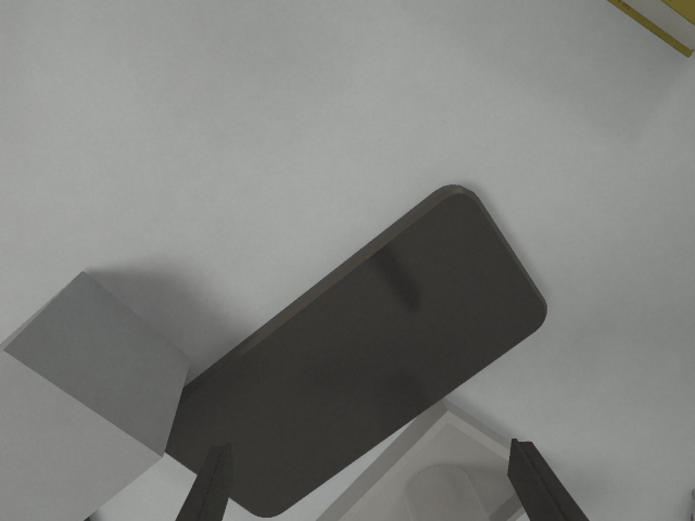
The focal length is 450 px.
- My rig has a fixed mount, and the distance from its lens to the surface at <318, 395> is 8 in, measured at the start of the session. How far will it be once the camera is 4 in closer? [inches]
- 4 in.
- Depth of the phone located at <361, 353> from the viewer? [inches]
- 7.8 in.
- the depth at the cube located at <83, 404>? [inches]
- 5.2 in.
